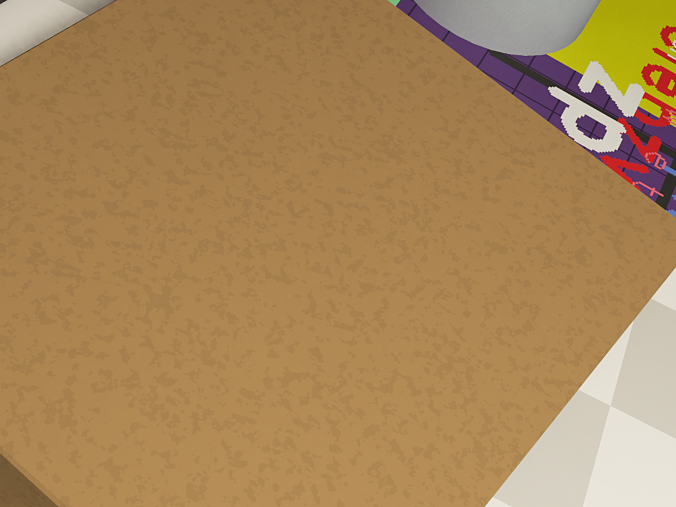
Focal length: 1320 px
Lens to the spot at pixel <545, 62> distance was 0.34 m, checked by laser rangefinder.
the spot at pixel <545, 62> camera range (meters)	0.34
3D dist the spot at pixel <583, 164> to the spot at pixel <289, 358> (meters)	0.09
